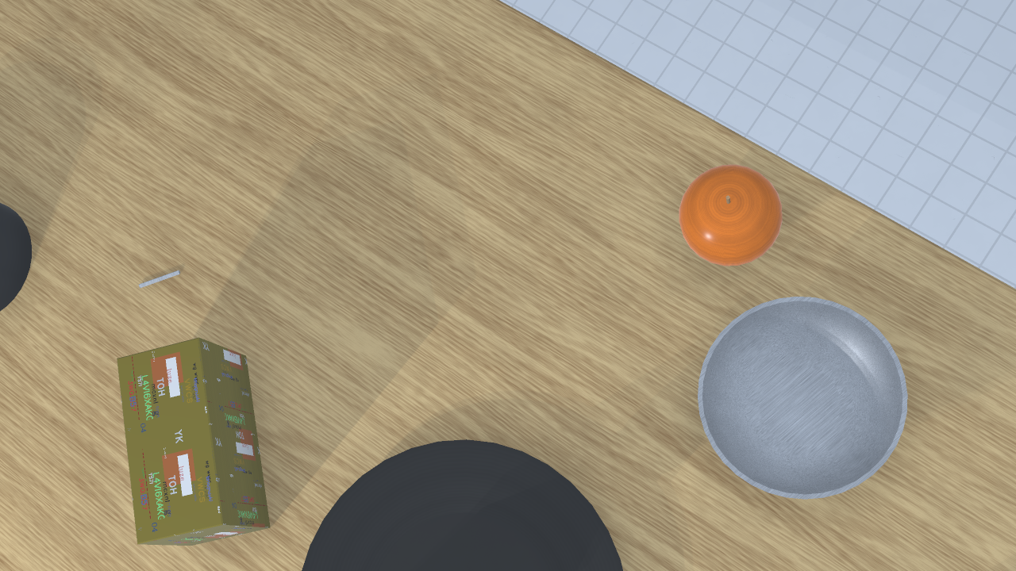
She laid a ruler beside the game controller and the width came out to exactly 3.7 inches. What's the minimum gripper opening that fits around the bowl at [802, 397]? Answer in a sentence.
That'd be about 5.1 inches.
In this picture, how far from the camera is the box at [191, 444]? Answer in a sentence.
The box at [191, 444] sits about 31.7 inches away.
